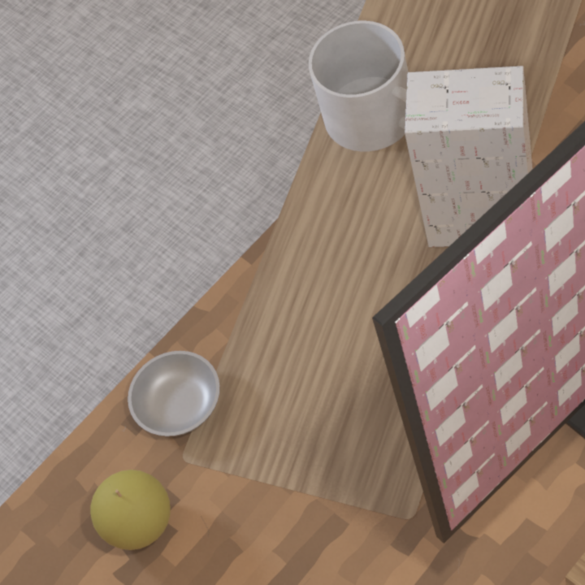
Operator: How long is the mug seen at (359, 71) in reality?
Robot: About 0.12 m.
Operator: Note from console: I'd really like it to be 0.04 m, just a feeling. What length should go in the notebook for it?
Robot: About 0.12 m.
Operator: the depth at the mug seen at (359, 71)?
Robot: About 1.46 m.
